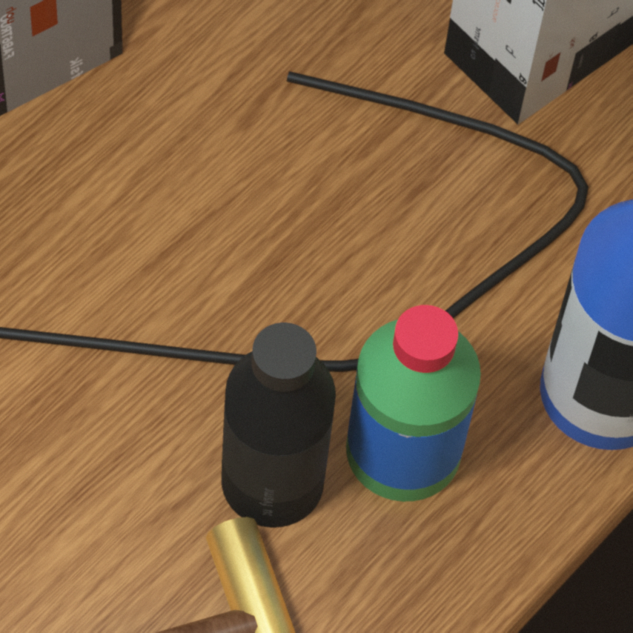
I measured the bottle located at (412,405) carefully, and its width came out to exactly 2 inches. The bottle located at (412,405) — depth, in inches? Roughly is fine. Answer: ~40 inches
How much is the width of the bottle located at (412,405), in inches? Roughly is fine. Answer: 2 inches
